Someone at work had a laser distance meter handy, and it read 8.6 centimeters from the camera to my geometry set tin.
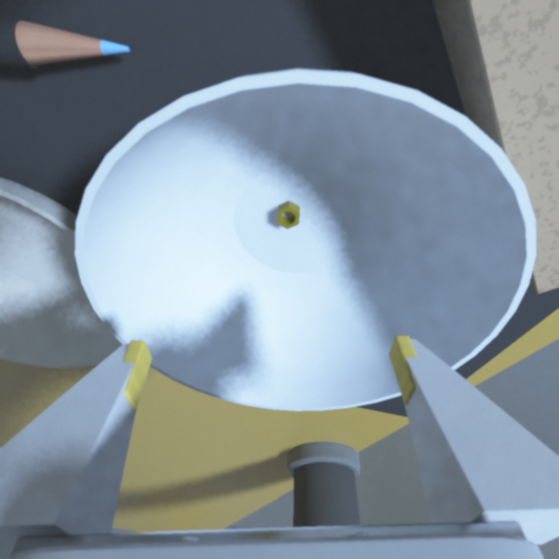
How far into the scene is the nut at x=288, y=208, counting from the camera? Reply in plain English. The nut at x=288, y=208 is at a depth of 18.7 centimeters.
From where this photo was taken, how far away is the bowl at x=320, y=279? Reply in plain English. The bowl at x=320, y=279 has a depth from the camera of 22.8 centimeters.
